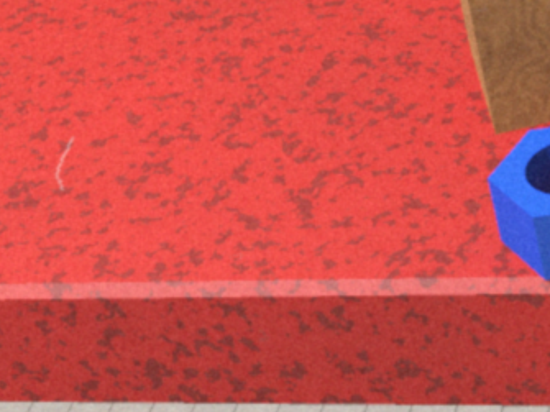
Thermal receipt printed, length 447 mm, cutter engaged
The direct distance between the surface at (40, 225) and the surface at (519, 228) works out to 100 mm.
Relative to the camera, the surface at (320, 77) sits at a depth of 370 mm.
